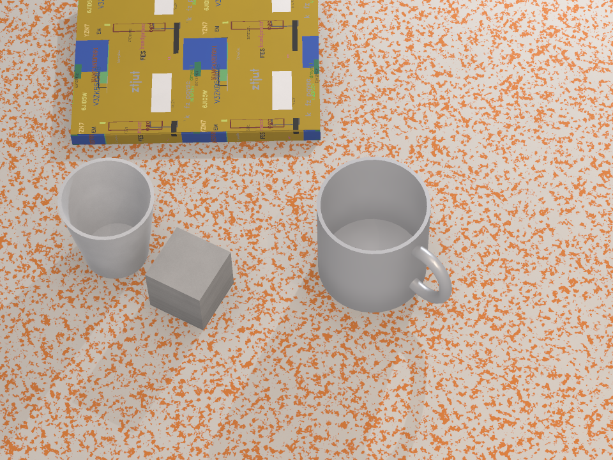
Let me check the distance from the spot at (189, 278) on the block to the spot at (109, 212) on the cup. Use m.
0.11
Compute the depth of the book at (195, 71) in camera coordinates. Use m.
1.68
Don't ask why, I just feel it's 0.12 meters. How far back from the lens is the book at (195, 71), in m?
1.68
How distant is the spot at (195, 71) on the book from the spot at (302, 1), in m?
0.12
